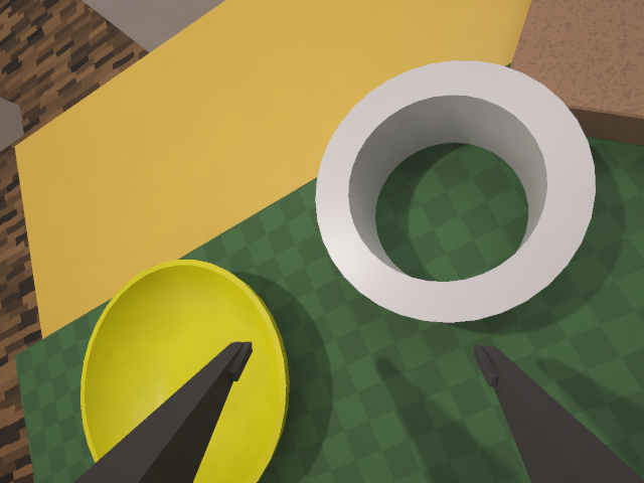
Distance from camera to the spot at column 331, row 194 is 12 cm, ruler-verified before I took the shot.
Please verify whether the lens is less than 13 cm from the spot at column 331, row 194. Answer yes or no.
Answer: yes
